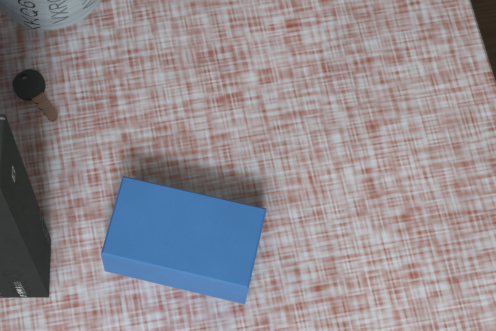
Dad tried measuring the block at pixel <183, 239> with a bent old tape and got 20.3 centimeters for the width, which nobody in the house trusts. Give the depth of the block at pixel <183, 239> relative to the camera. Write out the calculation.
Physical span ≈ 5.7 cm
Opposite edges: (171, 286), (192, 192)
Apparent span = √((192 - 171)² + (286 - 192)²) = 96 px
Focal length ≈ 1070 px
Distance from the camera = focal length · physical span / apparent span = 1070 · 5.7 / 96 = 63.5 cm
